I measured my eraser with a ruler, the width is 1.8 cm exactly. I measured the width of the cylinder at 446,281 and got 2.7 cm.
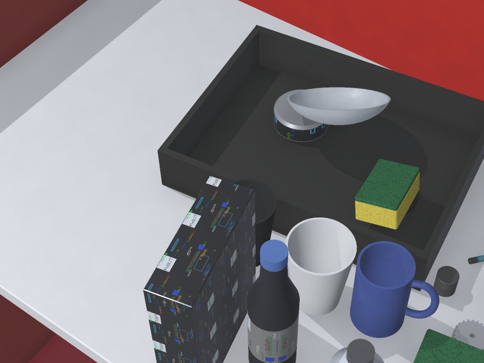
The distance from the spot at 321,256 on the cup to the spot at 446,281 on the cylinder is 16.2 cm.
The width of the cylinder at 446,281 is 2.7 cm.
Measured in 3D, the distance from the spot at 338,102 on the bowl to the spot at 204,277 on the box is 50 cm.
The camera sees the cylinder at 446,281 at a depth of 113.9 cm.
